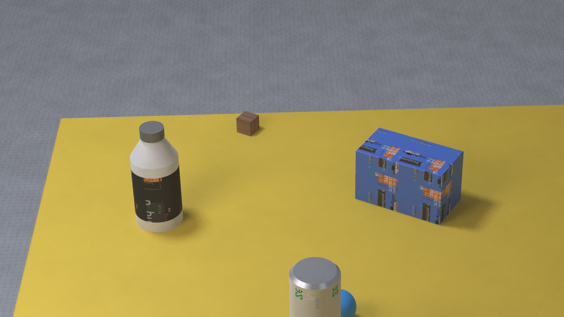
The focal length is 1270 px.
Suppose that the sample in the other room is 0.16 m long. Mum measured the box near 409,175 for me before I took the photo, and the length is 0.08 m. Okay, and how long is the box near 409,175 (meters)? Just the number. 0.08
